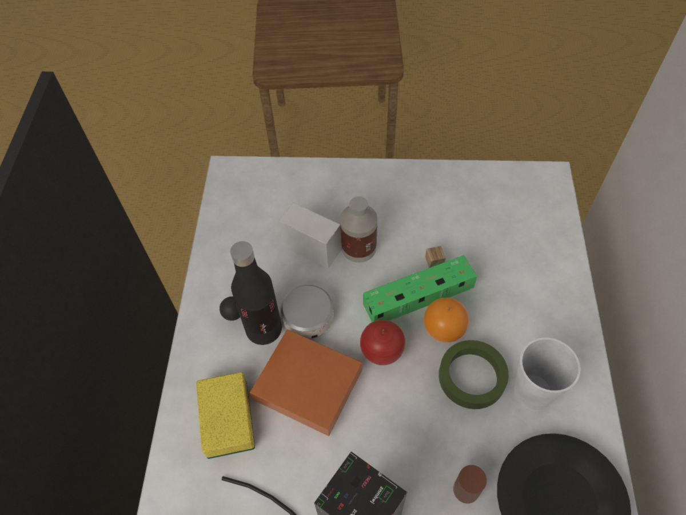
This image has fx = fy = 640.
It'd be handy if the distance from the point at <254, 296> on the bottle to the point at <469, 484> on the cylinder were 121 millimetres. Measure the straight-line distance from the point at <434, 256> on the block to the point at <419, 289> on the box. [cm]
8 cm
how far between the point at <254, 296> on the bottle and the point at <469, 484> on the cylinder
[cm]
38.7 cm
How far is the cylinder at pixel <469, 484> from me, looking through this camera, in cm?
84.5 cm
